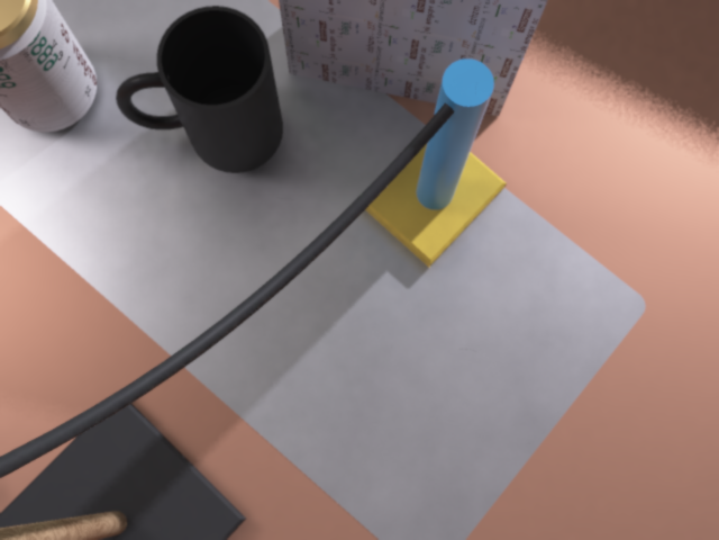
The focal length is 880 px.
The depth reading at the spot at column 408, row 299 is 62.7 centimeters.
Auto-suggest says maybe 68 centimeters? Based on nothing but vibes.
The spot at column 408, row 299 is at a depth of 62.7 centimeters.
